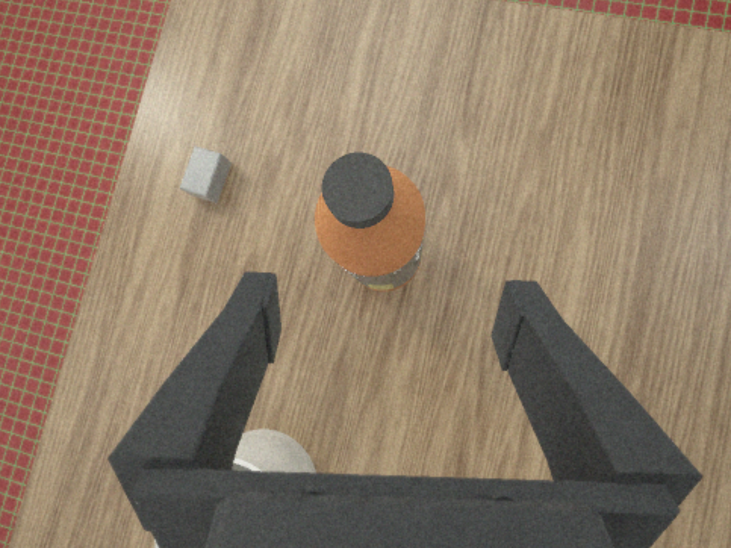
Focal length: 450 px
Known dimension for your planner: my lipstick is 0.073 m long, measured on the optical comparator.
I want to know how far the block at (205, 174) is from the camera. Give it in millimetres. 364 millimeters.
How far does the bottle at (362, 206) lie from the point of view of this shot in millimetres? 189 millimeters.
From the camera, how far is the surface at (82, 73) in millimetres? 1391 millimeters.
